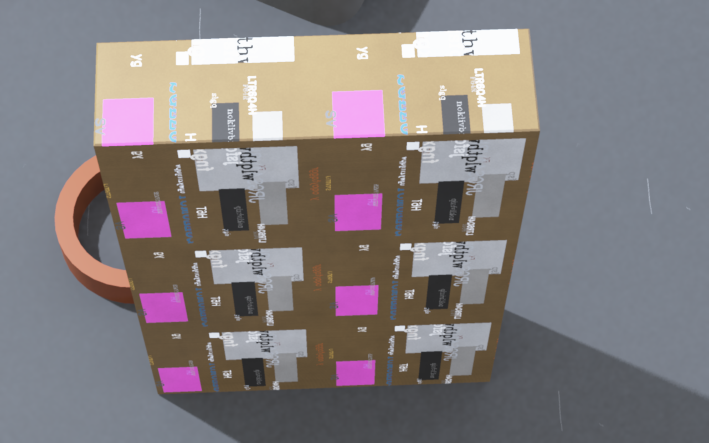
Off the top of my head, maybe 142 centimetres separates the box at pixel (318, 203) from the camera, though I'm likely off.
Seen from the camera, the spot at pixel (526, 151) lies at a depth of 79 centimetres.
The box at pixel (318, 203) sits 82 centimetres from the camera.
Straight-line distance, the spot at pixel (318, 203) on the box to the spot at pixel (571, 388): 28 centimetres.
